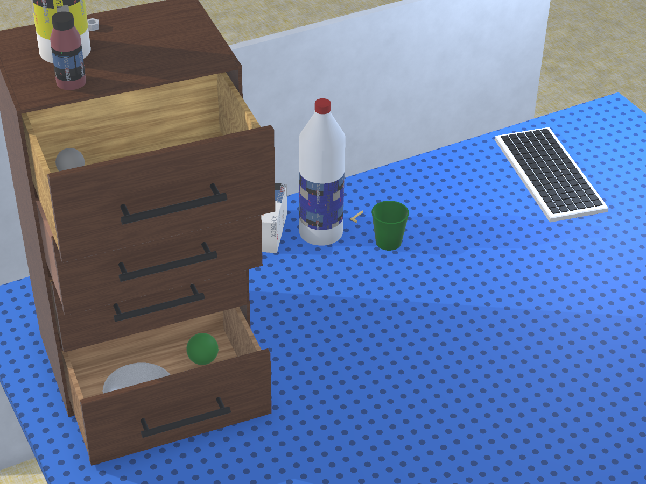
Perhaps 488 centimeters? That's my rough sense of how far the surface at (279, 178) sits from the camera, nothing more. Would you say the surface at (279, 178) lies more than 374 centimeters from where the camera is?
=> No
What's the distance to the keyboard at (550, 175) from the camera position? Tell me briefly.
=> 272 centimeters, roughly.
